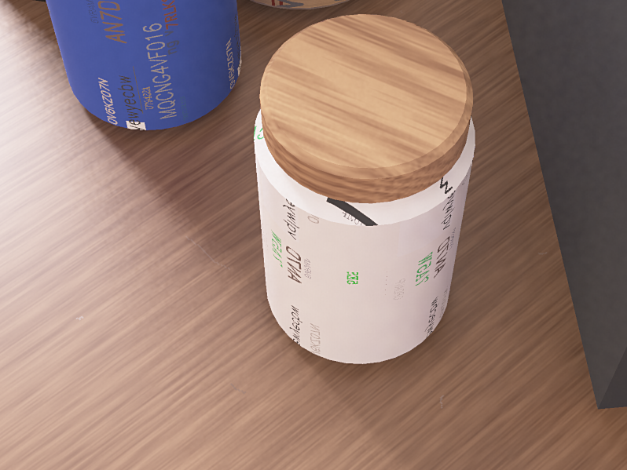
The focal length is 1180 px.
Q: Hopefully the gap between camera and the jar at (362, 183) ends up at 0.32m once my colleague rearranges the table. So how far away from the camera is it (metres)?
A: 0.304
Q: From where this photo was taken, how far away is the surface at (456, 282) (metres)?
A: 0.408
